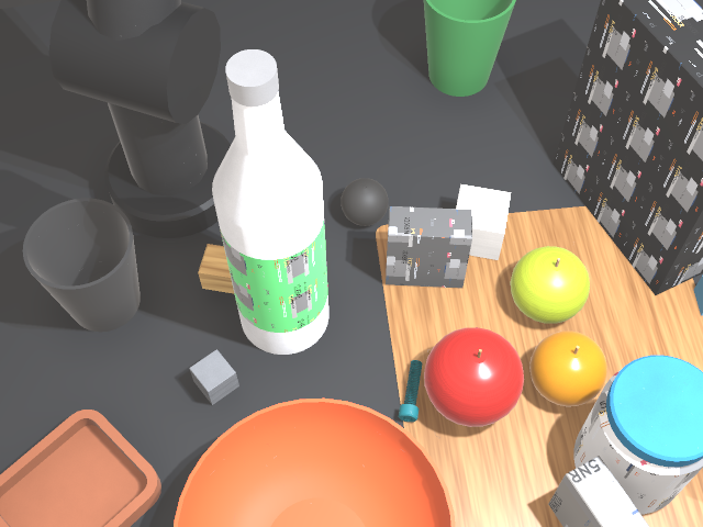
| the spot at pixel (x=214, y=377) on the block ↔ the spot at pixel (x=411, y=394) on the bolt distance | 15.8 centimetres |
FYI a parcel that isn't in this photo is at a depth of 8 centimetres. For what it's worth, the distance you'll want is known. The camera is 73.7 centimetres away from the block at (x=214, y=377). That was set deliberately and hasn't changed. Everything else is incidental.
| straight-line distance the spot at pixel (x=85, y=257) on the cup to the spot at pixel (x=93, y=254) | 0.8 centimetres |
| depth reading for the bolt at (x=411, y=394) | 74.3 centimetres |
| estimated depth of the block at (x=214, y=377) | 73.7 centimetres |
